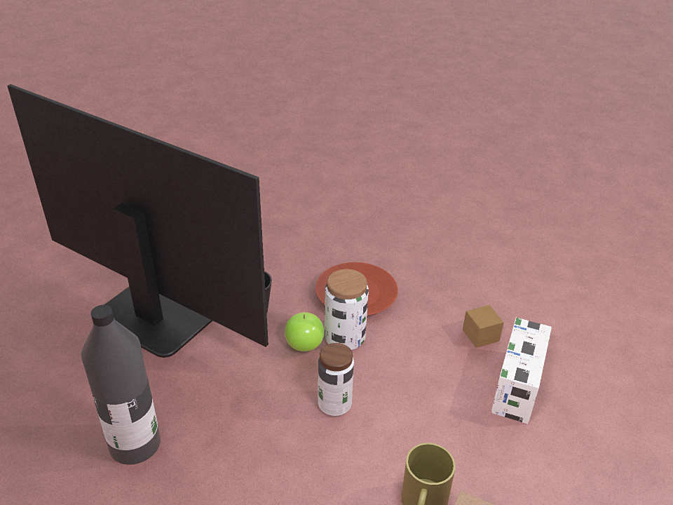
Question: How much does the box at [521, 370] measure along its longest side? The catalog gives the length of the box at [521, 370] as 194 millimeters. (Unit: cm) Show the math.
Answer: True span = 19.4 cm, as given
So the length is 19.4 cm.
